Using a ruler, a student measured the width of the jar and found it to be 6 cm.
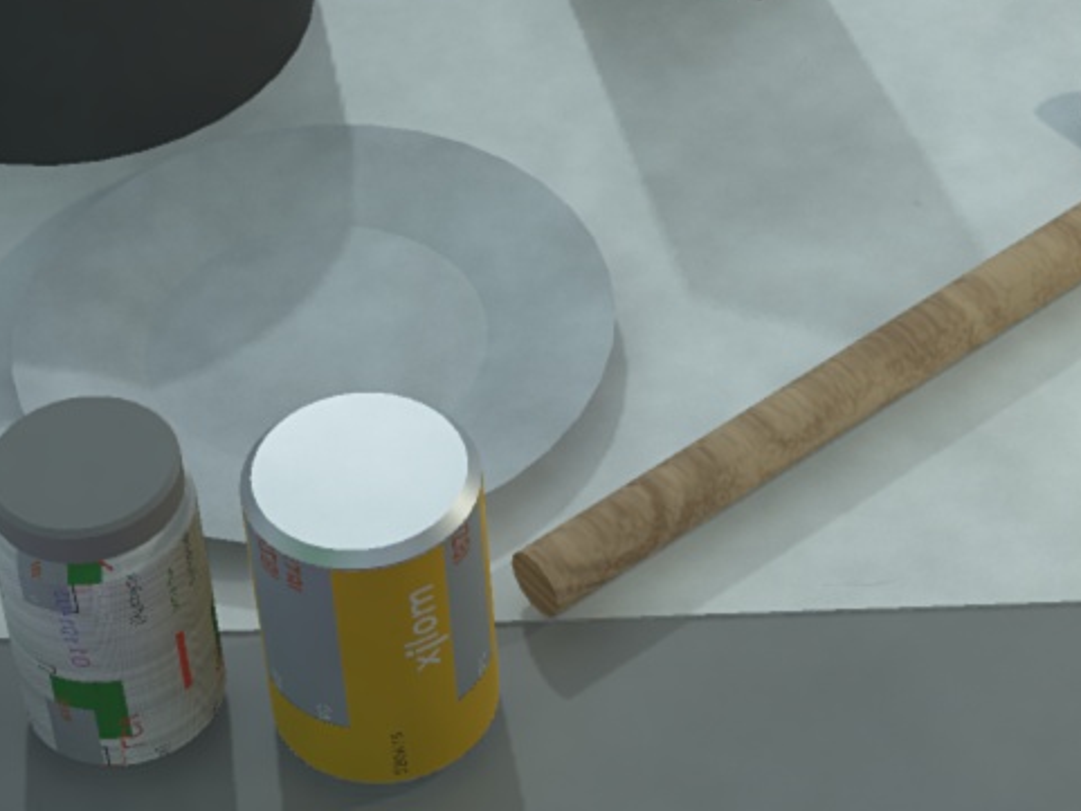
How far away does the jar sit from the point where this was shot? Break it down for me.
Physical size ≈ 6.0 cm (as stated)
Edge pixels: (3, 602), (205, 558)
Size in pixels = √((205 − 3)² + (602 − 558)²) = 207 px
Focal length ≈ 3450 px
Distance = focal length × physical size ÷ size in pixels = 3450 × 6.0 ÷ 207 = 100.0 cm
